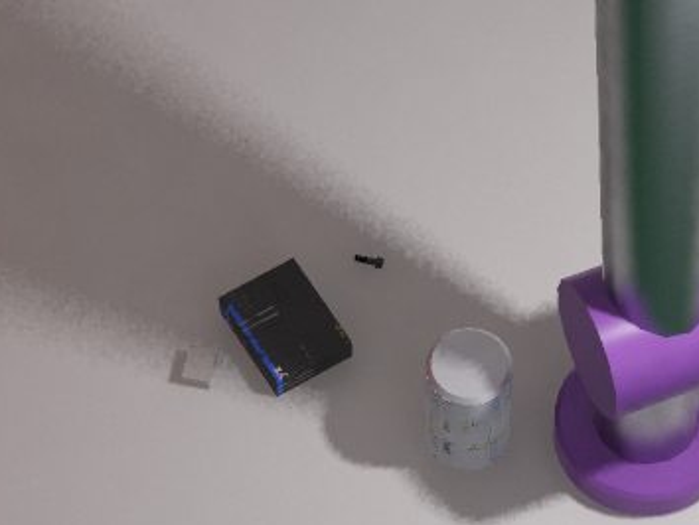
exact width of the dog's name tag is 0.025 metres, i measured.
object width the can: 0.06 metres
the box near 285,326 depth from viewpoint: 2.41 metres
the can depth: 2.27 metres
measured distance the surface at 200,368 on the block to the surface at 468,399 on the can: 0.25 metres
